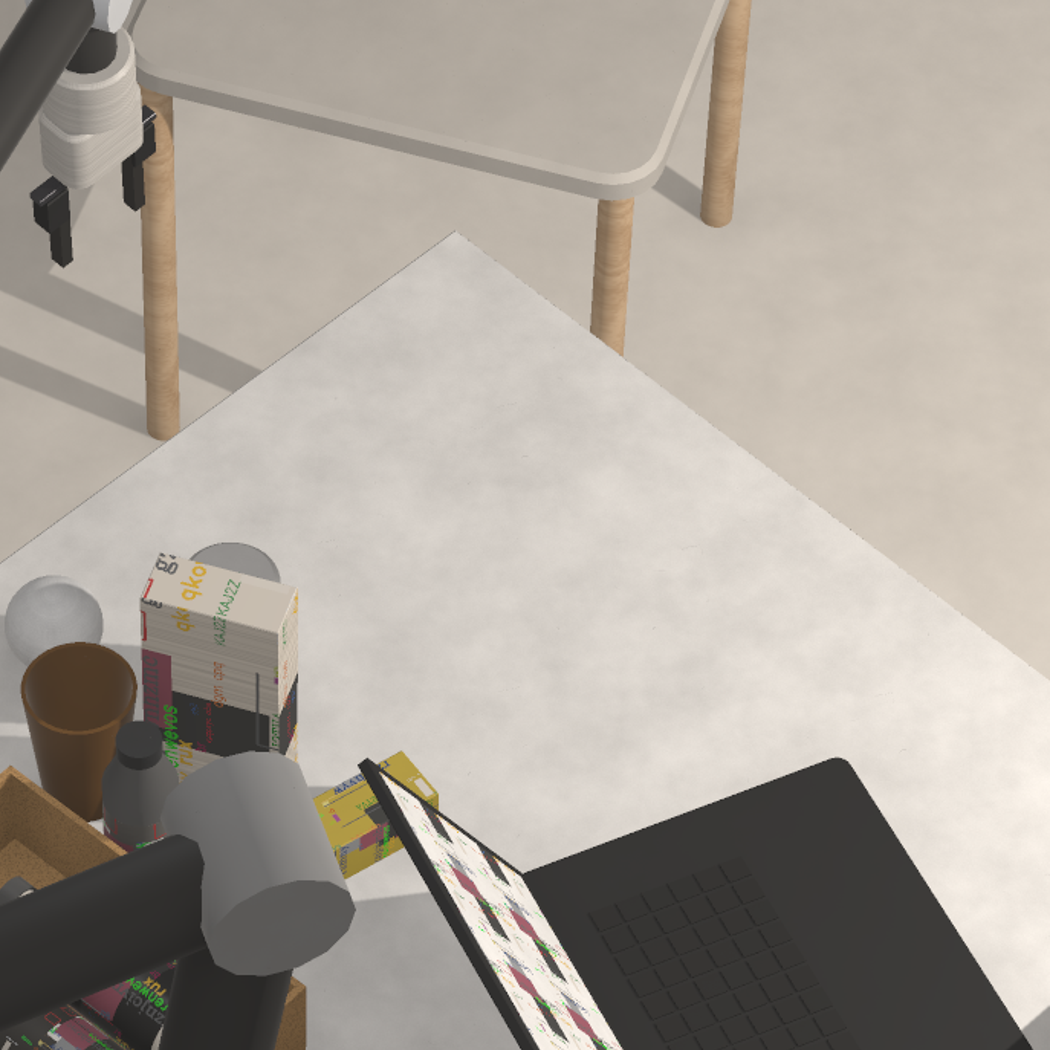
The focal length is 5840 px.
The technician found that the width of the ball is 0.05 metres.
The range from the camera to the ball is 3.02 metres.
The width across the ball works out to 0.05 metres.
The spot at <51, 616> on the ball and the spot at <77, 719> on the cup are 0.06 metres apart.
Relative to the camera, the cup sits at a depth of 3 metres.
